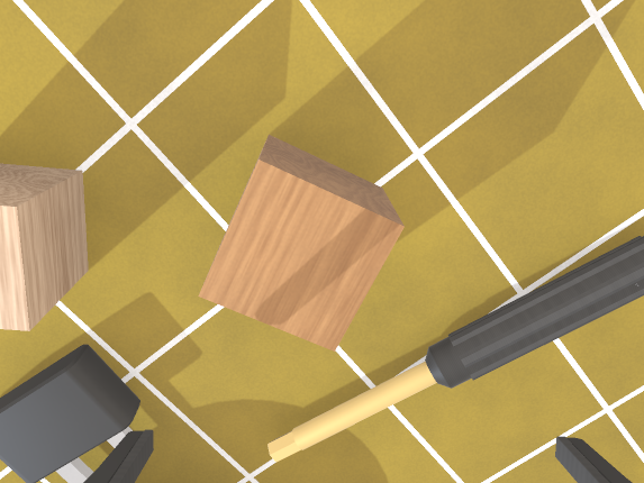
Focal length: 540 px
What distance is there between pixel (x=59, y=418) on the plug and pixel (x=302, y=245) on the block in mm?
100 mm.
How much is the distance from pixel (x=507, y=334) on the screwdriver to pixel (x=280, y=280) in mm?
74 mm.
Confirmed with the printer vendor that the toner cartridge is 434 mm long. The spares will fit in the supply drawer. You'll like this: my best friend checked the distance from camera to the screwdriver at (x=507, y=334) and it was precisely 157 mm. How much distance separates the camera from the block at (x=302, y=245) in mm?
122 mm.
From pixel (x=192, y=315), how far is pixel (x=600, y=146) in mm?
130 mm.
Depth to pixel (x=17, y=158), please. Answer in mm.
149 mm.
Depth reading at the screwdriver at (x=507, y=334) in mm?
157 mm.
